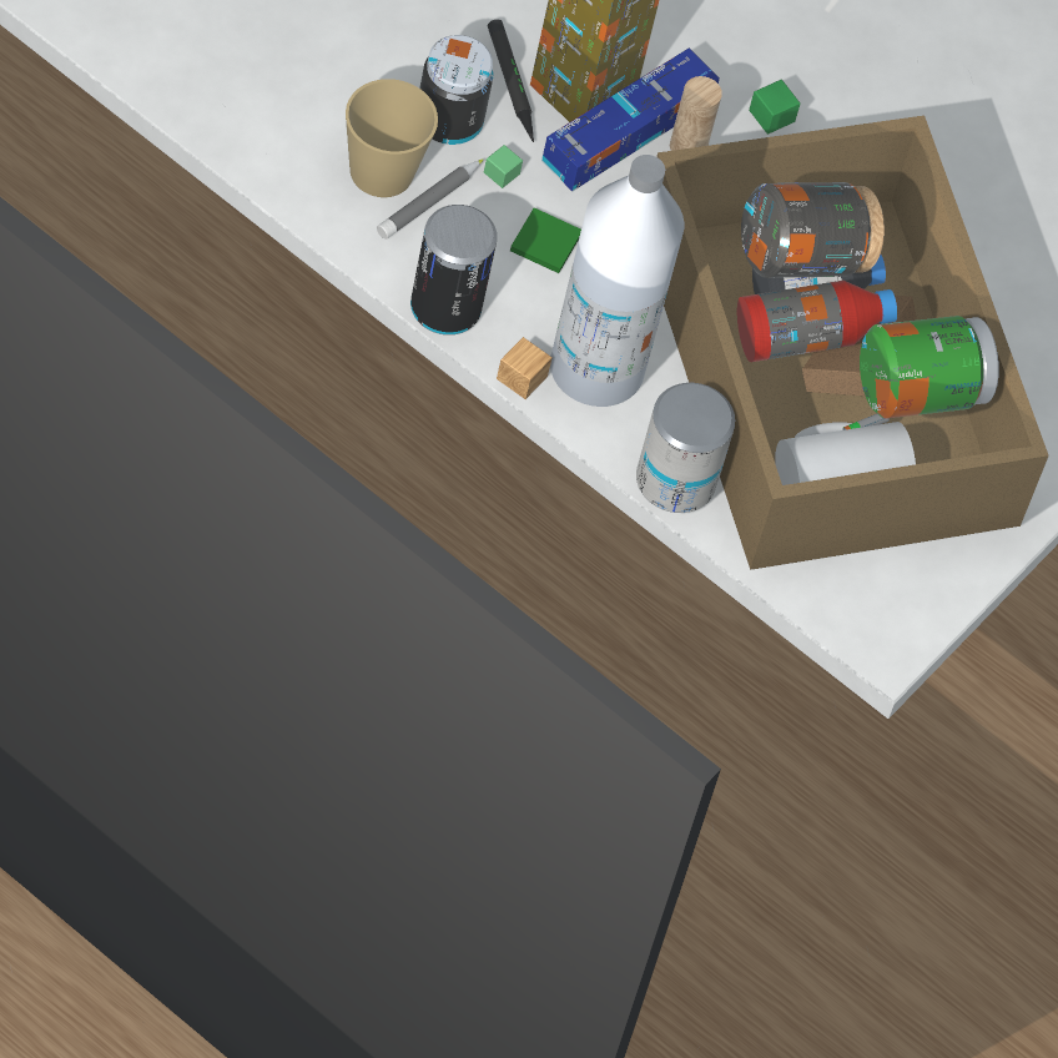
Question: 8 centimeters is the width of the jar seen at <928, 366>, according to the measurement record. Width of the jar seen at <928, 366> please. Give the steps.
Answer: Physical span ≈ 8.0 cm, as given
No estimate is needed, so the answer is 8.0 cm.
